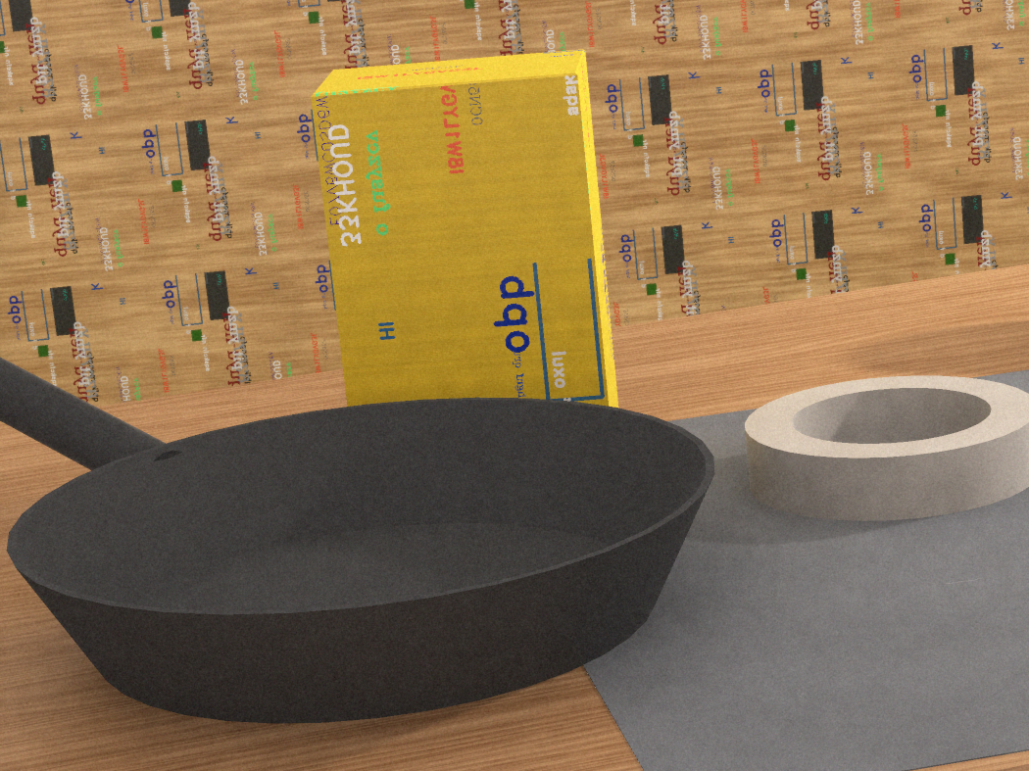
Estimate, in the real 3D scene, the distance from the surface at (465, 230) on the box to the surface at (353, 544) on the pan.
12.9 cm.
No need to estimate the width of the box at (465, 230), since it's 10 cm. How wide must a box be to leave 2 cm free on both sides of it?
14 cm.
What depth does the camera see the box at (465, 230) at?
107.9 cm.
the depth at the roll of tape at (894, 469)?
102.6 cm.
